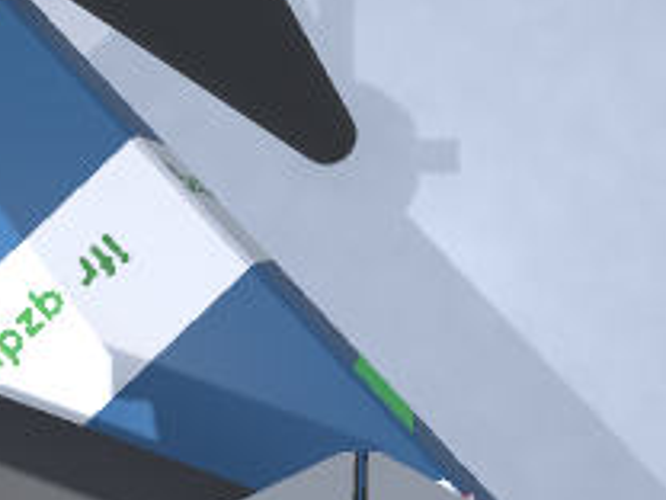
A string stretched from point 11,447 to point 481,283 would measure 88 cm.
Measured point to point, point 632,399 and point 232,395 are 92 cm apart.
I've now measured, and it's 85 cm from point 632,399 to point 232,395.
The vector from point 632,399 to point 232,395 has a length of 85 cm.
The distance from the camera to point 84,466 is 18 cm.
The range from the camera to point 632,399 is 92 cm.
